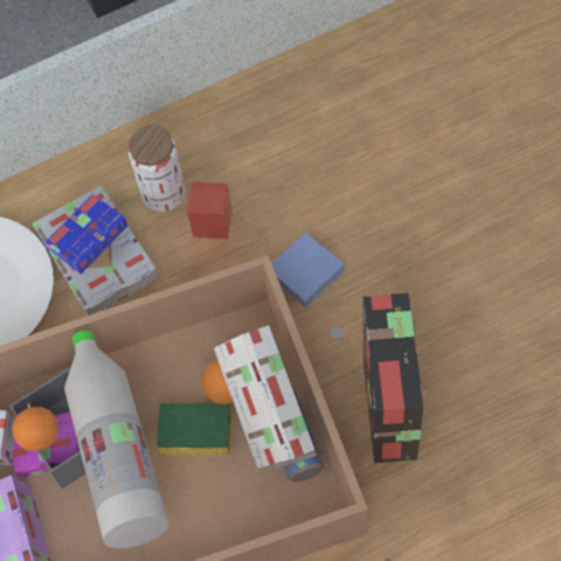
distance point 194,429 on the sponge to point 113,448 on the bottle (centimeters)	17
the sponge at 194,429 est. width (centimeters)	7
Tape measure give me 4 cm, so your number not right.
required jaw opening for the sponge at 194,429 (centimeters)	4
